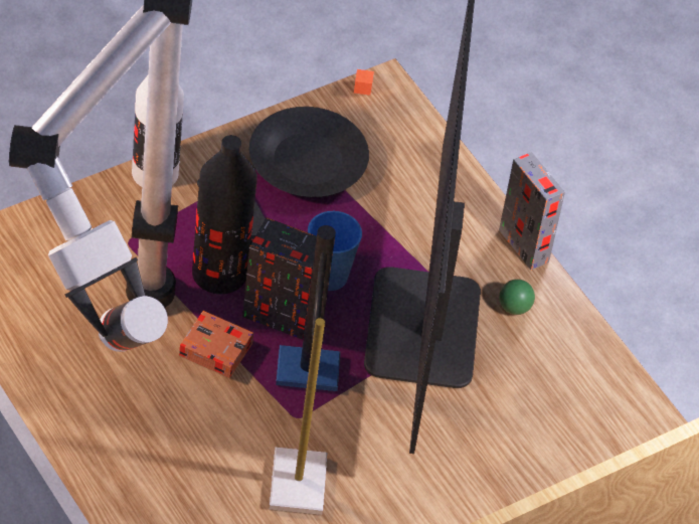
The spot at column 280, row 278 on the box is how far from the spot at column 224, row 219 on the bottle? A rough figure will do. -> roughly 12 cm
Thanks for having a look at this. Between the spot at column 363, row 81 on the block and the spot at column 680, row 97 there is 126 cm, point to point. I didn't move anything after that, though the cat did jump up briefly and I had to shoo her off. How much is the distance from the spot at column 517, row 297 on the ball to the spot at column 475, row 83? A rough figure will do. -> Straight line: 141 cm.
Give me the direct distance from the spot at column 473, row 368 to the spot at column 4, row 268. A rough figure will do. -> It comes to 78 cm.
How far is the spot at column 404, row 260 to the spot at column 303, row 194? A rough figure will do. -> Straight line: 21 cm.
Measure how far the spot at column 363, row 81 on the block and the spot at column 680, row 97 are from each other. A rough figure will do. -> It's 126 cm, as stated.
